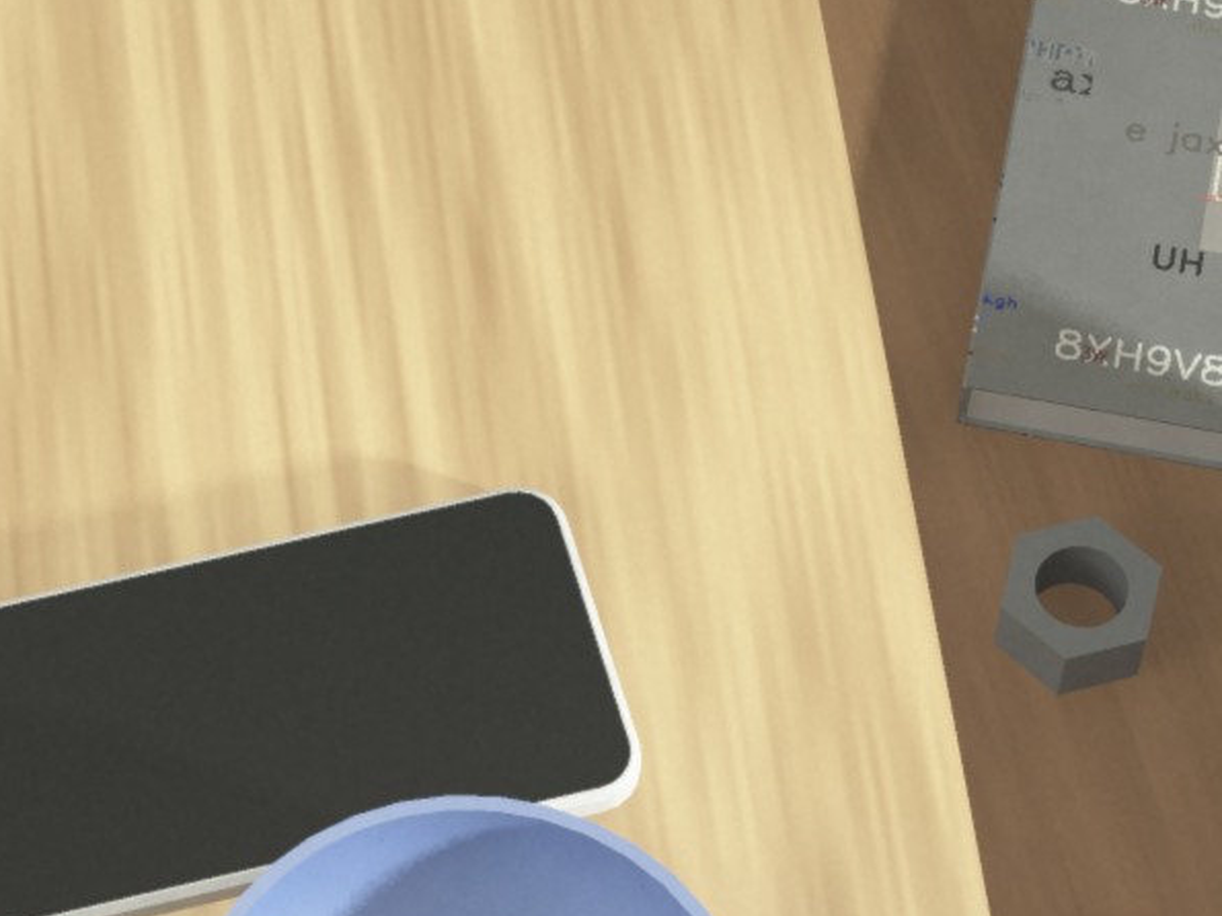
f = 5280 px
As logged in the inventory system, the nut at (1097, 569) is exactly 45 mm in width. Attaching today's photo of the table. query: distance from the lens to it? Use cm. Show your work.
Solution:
True span ≈ 4.5 cm (from the question)
Endpoints: (1004, 589), (1149, 621)
Apparent span = √((1149 − 1004)² + (621 − 589)²) = 148 px
Depth = focal length × true span ÷ apparent span = 5280 × 4.5 ÷ 148 = 160.5 cm
